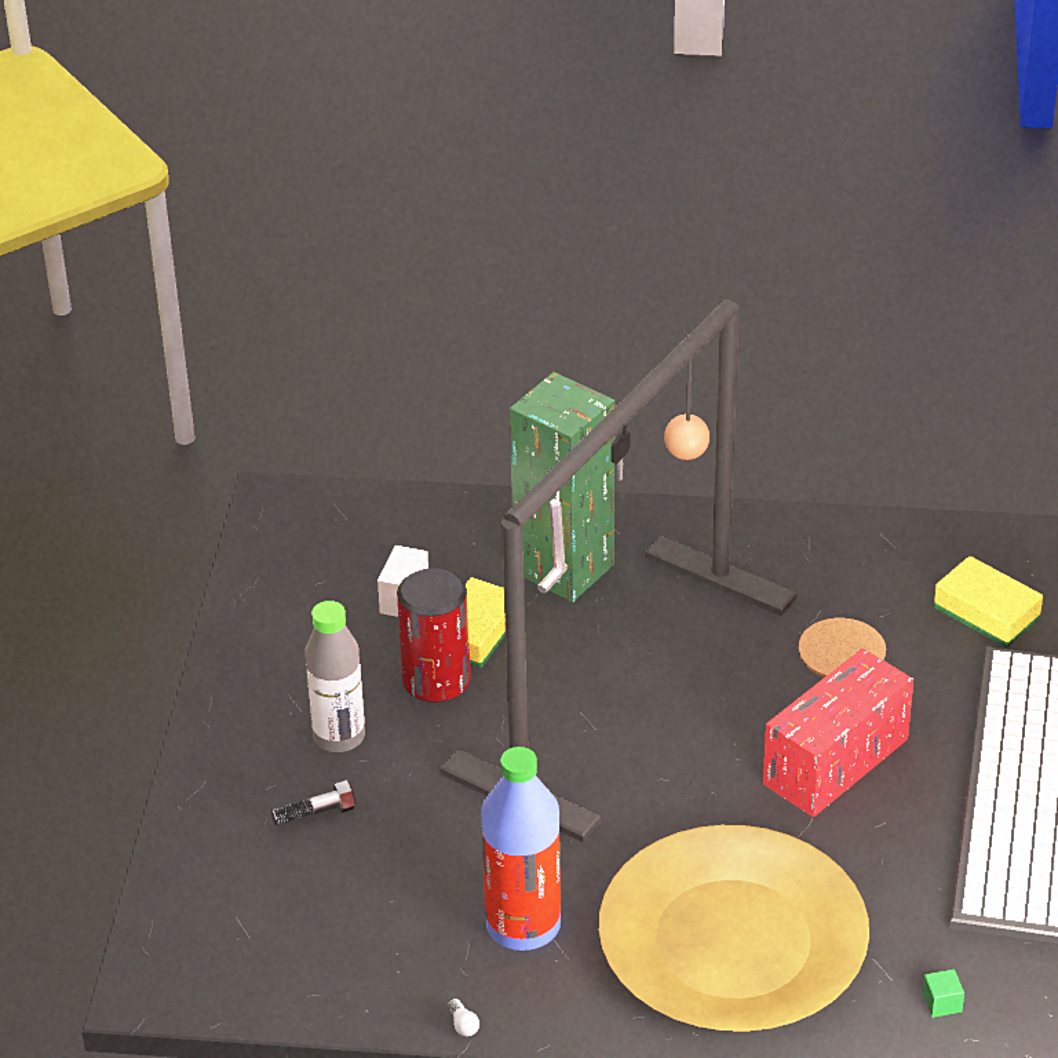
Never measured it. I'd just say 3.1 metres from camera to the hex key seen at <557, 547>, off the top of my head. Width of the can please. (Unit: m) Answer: About 0.07 metres.
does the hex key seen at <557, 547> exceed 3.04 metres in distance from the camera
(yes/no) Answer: No.
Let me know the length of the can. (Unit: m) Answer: About 0.13 metres.
